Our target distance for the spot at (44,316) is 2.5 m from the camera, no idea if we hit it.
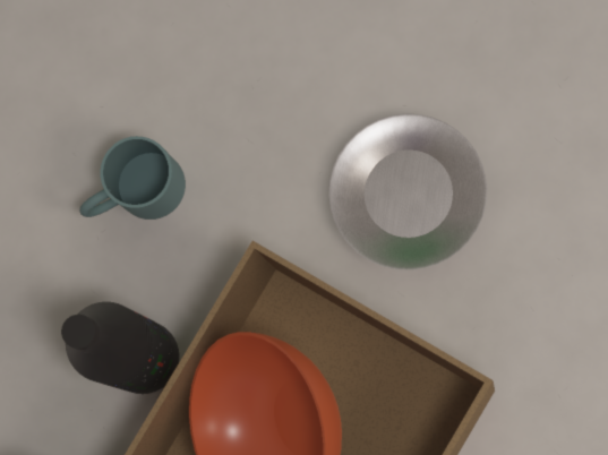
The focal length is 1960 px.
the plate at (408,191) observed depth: 2 m
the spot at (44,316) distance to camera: 2.03 m
